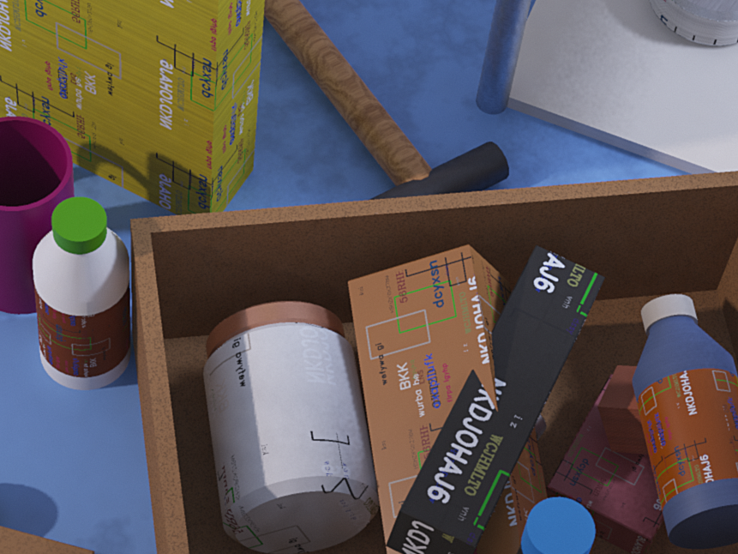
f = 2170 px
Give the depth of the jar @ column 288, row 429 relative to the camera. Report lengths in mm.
1193 mm
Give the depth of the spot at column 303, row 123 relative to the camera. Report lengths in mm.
1421 mm
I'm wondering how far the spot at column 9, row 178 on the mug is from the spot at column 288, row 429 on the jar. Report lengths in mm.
255 mm
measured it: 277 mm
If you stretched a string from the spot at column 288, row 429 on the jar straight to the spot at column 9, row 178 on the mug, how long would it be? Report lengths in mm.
277 mm
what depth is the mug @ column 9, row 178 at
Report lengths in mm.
1424 mm
